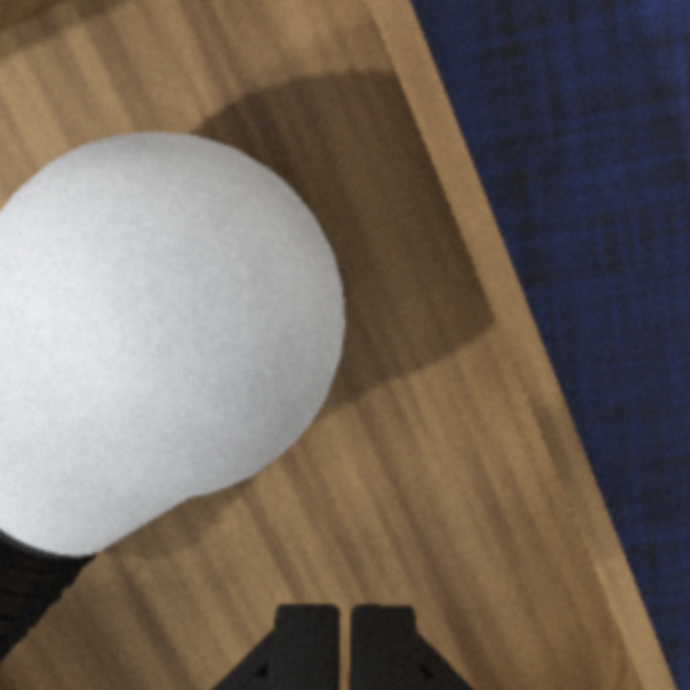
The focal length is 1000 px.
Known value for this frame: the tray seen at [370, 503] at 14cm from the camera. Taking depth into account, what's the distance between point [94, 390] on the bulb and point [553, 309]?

Approximately 6.6cm.

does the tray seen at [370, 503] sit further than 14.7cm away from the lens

Nope.

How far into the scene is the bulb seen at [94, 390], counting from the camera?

Approximately 9.3cm.

